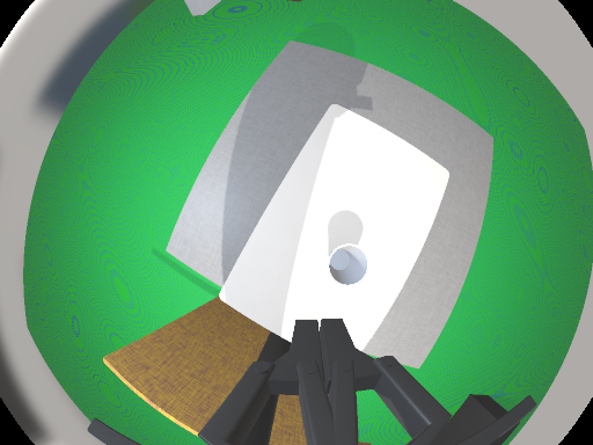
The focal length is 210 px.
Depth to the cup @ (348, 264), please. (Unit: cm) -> roughly 44.8 cm
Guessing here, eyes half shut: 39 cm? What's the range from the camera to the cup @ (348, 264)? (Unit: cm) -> roughly 44.8 cm
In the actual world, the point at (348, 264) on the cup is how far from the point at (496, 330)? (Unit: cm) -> roughly 183.4 cm
